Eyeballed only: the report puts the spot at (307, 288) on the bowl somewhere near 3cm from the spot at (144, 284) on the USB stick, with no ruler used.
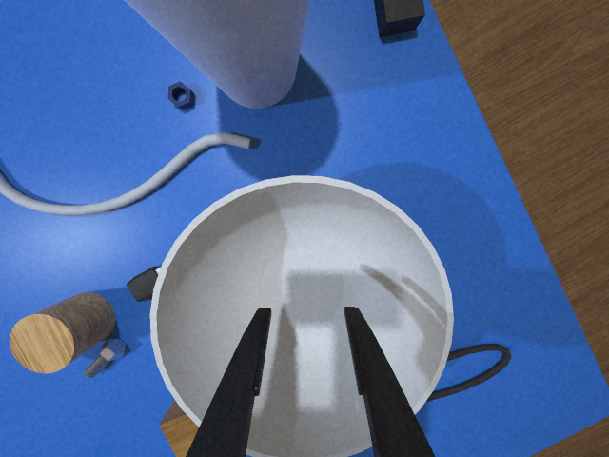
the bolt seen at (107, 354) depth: 17.1cm
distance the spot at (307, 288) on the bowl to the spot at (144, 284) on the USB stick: 10.6cm
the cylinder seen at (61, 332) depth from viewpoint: 14.7cm
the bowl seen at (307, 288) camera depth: 17.8cm
